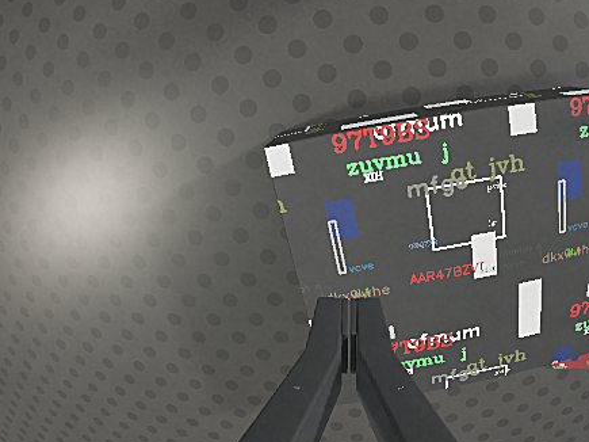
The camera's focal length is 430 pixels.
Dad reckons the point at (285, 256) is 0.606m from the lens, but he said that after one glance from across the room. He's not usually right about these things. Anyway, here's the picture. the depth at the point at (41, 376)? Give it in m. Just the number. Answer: 0.451
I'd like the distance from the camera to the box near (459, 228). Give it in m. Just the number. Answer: 0.254
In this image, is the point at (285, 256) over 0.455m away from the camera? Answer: no
